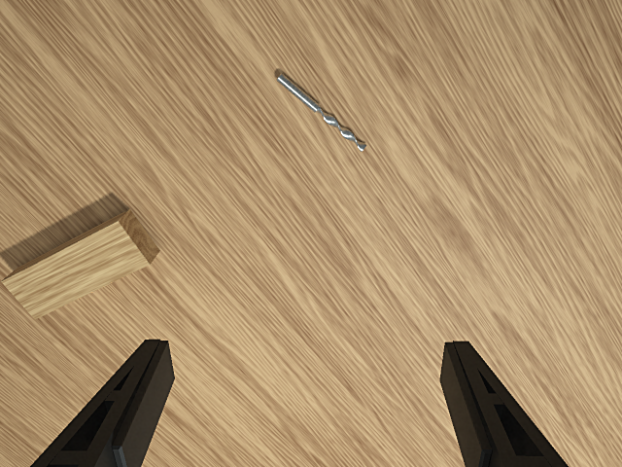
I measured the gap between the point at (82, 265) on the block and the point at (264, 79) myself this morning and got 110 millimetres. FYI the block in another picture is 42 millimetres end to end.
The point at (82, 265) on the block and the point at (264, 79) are 110 millimetres apart.
